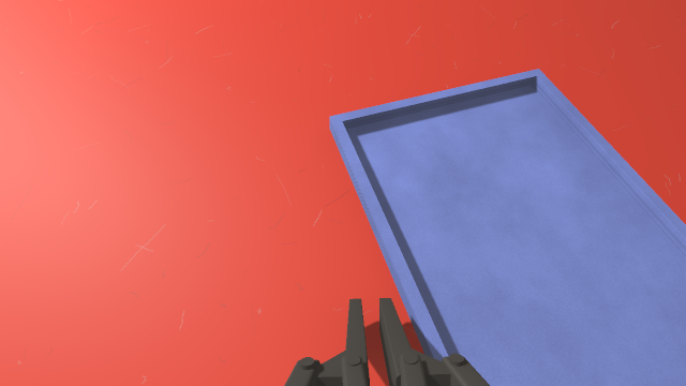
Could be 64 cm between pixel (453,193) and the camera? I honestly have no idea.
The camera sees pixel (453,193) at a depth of 20.2 cm.
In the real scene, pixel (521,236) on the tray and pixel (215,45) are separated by 25.9 cm, point to point.
